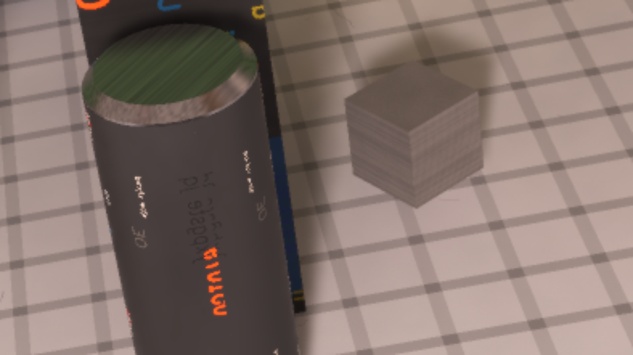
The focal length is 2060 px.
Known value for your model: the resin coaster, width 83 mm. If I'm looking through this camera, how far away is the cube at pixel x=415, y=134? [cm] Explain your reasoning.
Physical size ≈ 5.5 cm
Opposite edges: (353, 169), (478, 96)
Size in the image = √((478 − 353)² + (169 − 96)²) = 145 px
Depth = focal length × physical size ÷ size in the image = 2060 × 5.5 ÷ 145 = 78.1 cm
